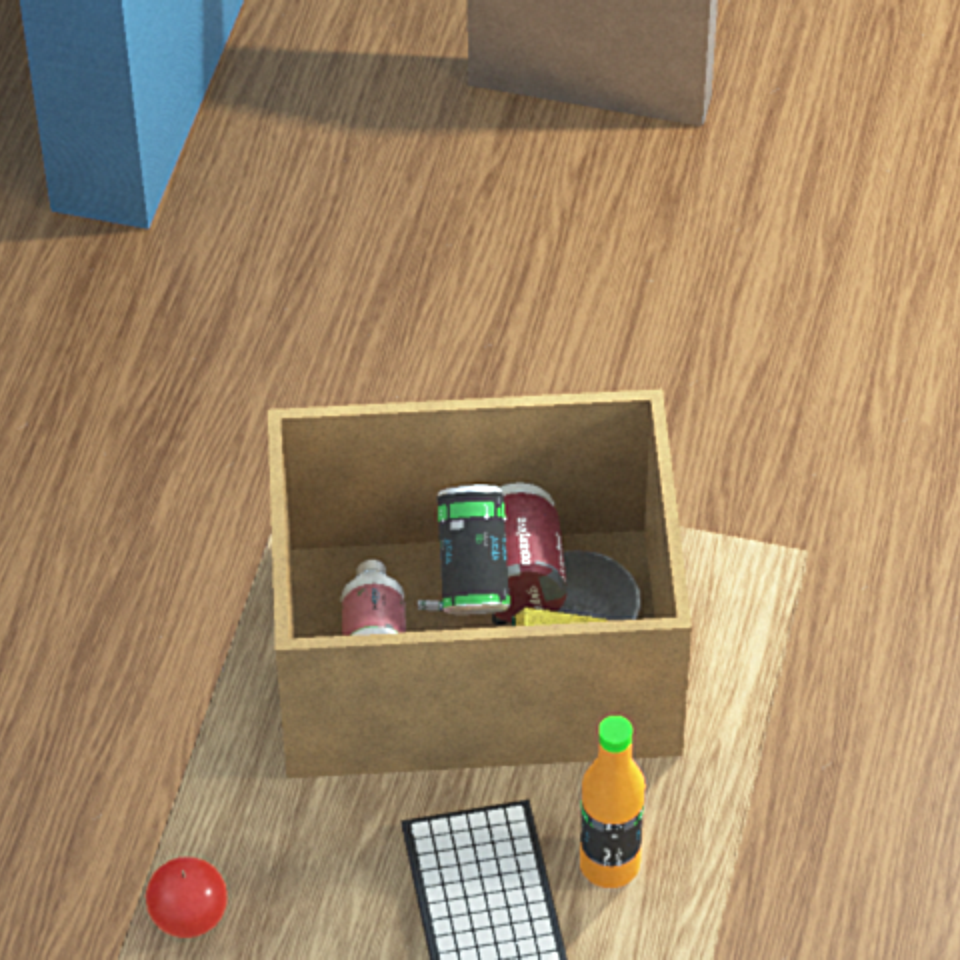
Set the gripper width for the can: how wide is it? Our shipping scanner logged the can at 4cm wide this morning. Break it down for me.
Physical size ≈ 4.0 cm (as stated)
There's nothing to calculate: the width is 4.0 cm.
